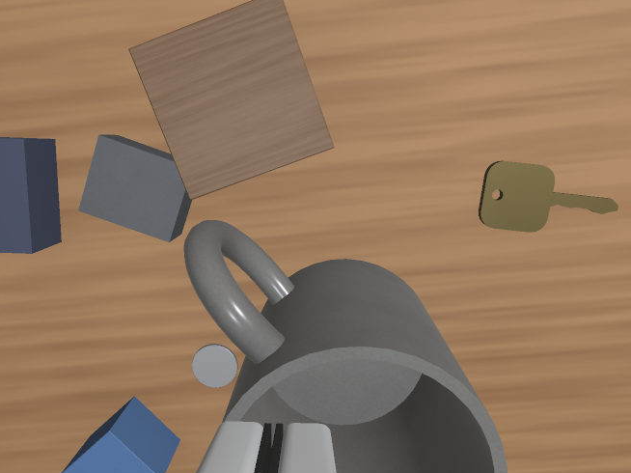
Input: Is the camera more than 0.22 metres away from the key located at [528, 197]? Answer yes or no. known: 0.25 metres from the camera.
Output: Yes.
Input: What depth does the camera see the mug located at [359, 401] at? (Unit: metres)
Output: The depth is 0.27 metres.
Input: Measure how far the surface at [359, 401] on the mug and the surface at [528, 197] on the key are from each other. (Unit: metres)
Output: I get 0.13 metres.
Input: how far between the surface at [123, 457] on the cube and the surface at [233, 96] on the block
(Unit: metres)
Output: 0.17 metres
